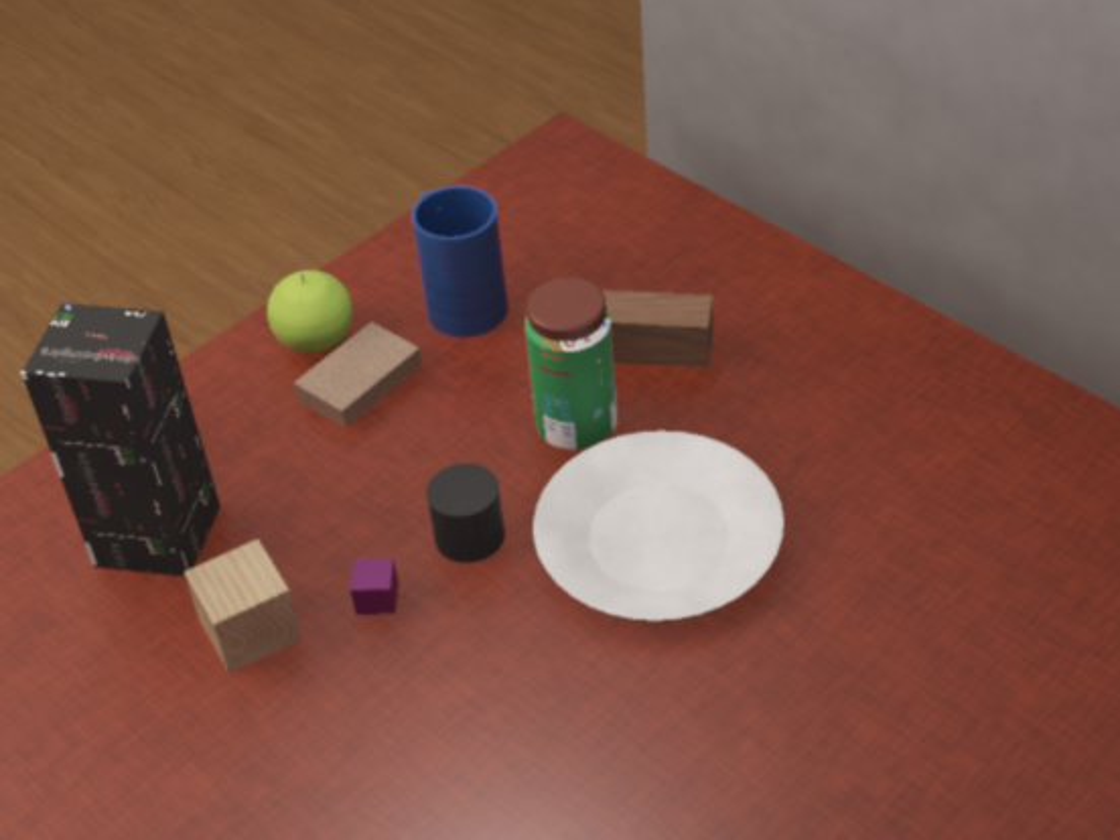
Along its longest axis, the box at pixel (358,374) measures 0.09 meters.
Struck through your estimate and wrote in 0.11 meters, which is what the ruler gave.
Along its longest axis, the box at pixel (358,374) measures 0.11 meters.
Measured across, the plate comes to 0.22 meters.
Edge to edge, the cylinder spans 0.06 meters.
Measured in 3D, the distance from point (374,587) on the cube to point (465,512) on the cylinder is 0.1 meters.
